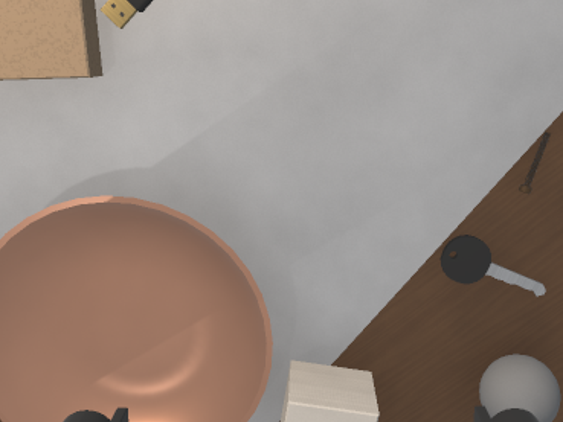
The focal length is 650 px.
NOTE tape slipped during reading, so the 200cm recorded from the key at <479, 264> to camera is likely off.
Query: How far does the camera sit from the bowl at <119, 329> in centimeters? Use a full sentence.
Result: The distance from the camera to the bowl at <119, 329> is 34.8cm.
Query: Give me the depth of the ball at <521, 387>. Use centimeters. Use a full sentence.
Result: Measured from the camera, the ball at <521, 387> is 31.3cm away.
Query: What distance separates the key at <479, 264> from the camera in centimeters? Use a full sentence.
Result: The depth of the key at <479, 264> is 33.2cm.
